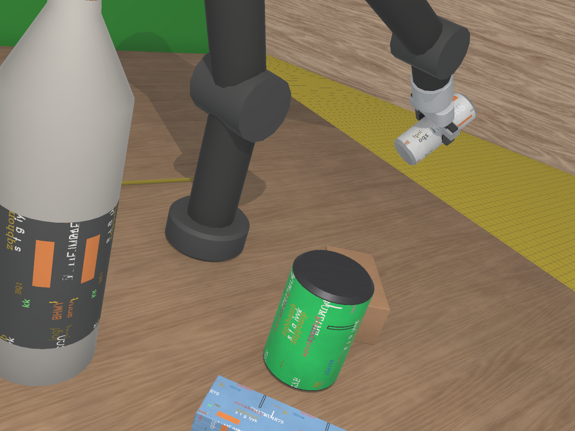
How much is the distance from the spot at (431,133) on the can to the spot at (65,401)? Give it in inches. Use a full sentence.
Taking depth into account, the spot at (431,133) on the can and the spot at (65,401) are 28 in apart.

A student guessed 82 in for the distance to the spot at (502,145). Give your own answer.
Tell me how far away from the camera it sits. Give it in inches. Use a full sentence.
The distance between the lens and the spot at (502,145) is 136 in.

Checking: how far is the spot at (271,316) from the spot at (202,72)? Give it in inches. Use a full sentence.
The spot at (271,316) and the spot at (202,72) are 10 in apart.

